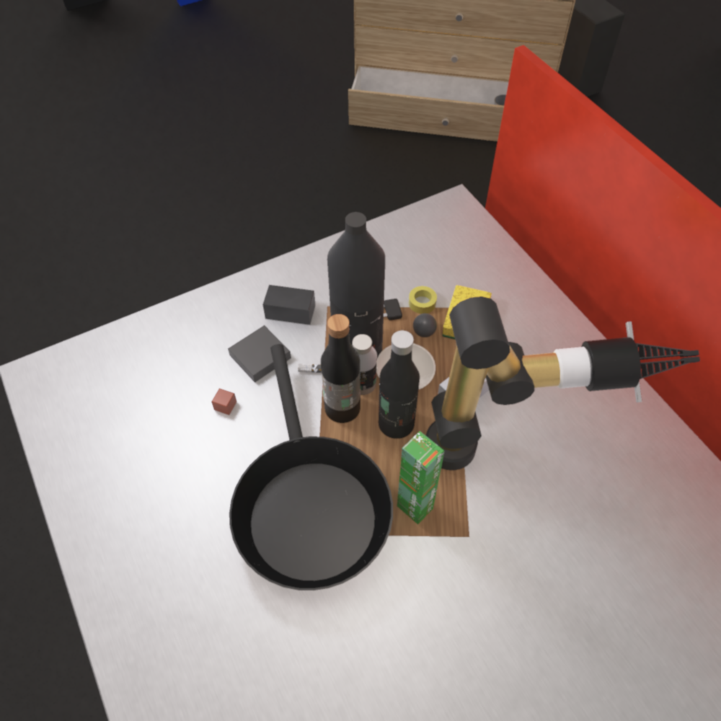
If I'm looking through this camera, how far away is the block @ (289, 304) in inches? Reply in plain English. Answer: About 49.8 inches.
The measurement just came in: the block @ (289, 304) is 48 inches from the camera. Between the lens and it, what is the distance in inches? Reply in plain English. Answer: The depth is 48 inches.
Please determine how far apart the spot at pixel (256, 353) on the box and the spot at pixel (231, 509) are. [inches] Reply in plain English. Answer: It comes to 11.2 inches.
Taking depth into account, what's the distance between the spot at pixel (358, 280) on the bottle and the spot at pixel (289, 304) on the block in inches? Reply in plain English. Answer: Straight line: 9.5 inches.
